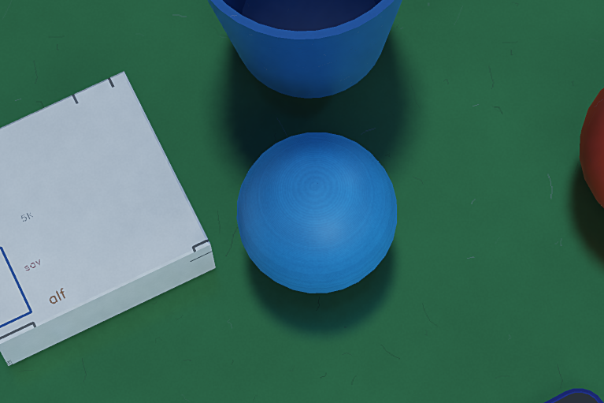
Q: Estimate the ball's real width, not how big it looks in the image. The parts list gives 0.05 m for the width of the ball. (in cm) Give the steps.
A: Real span = 5.0 cm (your figure)
There's nothing to calculate: the width is 5.0 cm.
